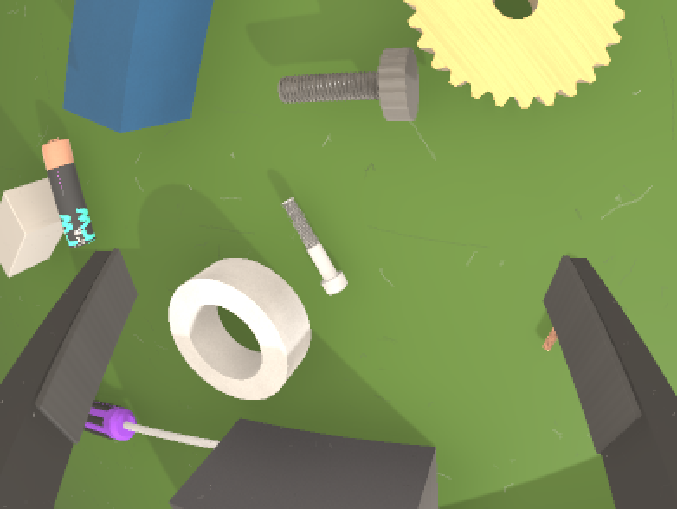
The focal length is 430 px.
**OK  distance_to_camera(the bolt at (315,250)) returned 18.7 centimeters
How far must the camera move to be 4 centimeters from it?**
14.7 centimeters

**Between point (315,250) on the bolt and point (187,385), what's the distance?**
Roughly 15.8 centimeters

